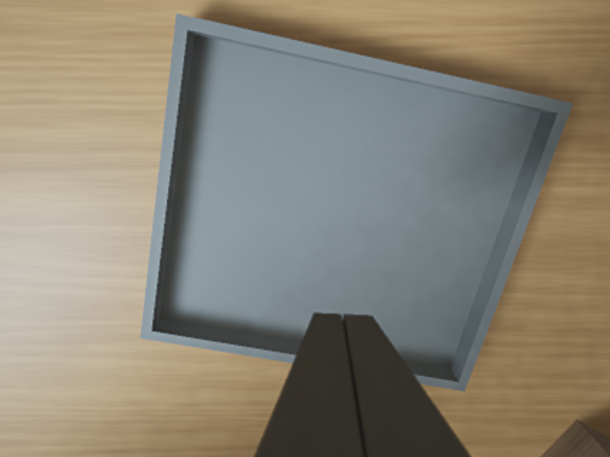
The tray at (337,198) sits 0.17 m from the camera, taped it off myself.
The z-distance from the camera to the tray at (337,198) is 0.17 m.
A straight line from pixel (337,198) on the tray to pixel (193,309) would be 0.083 m long.
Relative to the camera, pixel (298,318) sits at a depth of 0.188 m.
